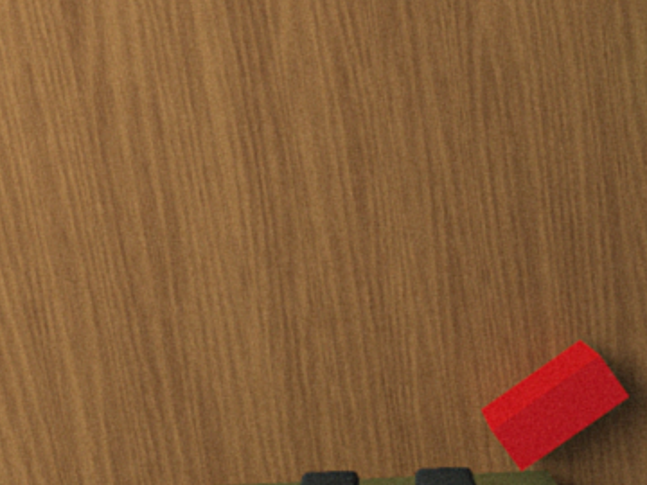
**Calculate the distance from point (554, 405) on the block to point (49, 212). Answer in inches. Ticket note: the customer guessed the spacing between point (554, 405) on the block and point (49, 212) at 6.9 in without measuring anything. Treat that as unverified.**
8.3 in

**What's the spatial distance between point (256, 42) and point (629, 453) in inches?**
9 in

